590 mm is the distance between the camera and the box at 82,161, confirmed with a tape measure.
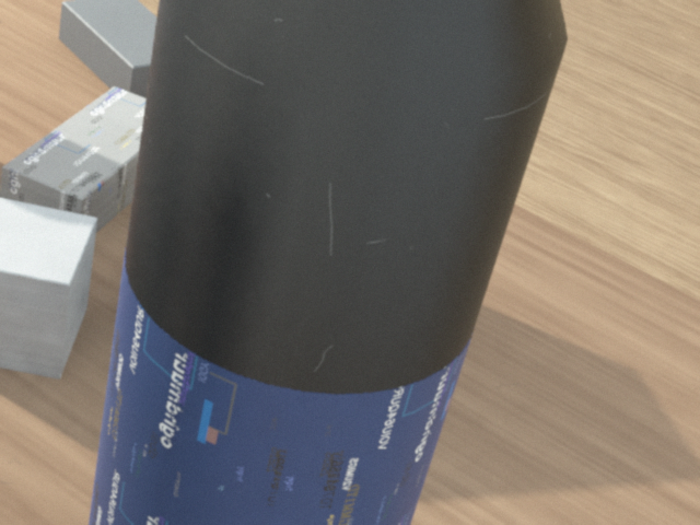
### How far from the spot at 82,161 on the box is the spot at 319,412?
319 mm

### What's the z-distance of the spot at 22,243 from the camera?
502 mm

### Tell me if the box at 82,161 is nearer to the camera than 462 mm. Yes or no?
no

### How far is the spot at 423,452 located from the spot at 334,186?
93 mm

